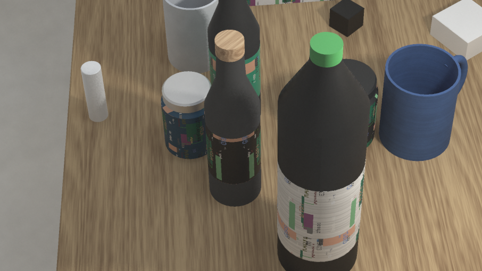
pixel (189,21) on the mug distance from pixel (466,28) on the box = 35.9cm.
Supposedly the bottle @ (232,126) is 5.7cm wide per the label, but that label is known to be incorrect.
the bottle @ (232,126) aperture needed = 5.8cm.
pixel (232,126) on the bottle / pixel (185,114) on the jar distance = 10.6cm.
